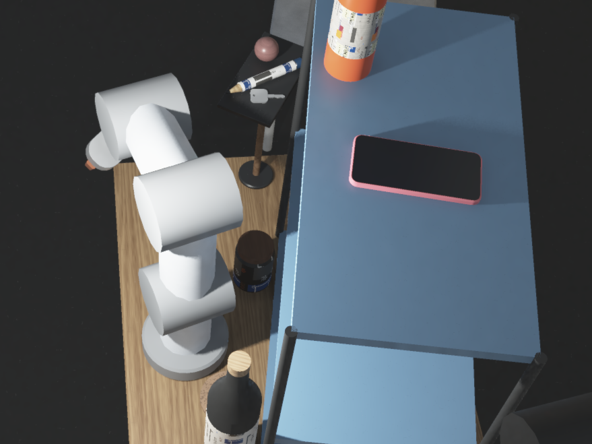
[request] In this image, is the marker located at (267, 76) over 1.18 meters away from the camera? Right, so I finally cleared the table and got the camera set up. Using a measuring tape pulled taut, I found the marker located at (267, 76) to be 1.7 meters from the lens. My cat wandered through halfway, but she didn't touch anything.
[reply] yes
